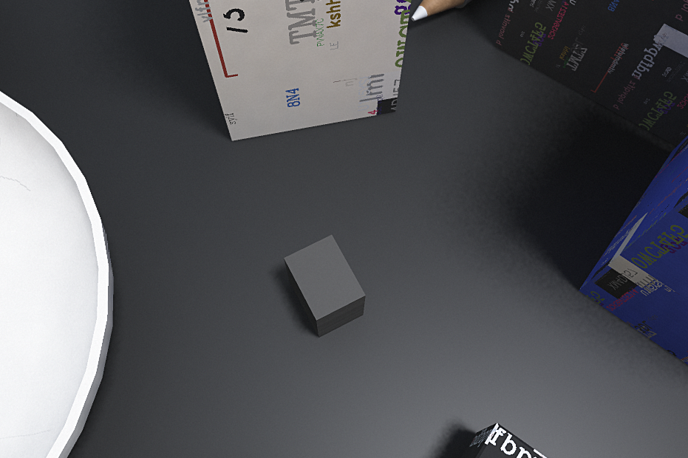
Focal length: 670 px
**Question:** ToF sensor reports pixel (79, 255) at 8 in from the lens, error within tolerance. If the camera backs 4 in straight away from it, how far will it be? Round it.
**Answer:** 12 in

